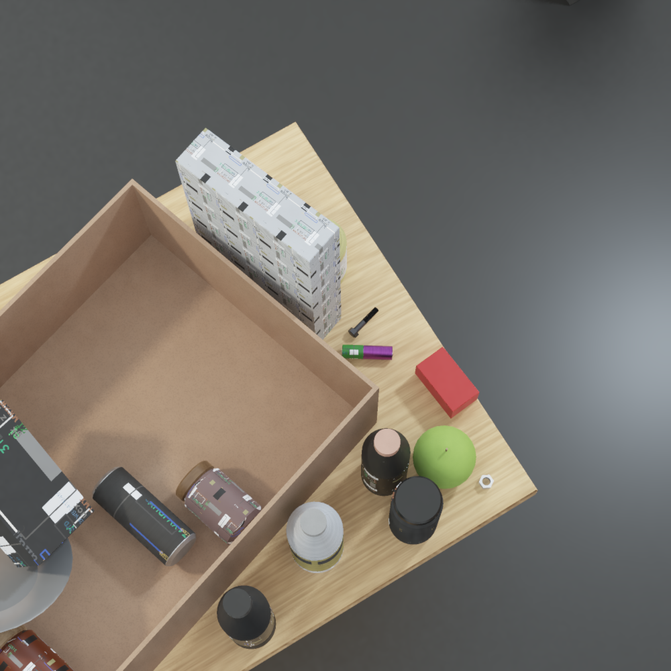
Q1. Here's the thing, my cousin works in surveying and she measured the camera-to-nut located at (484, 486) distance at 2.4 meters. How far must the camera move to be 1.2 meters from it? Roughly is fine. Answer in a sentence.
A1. That comes to 1.2 meters.

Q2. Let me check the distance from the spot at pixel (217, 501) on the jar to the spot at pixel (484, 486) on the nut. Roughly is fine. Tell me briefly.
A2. 0.5 meters

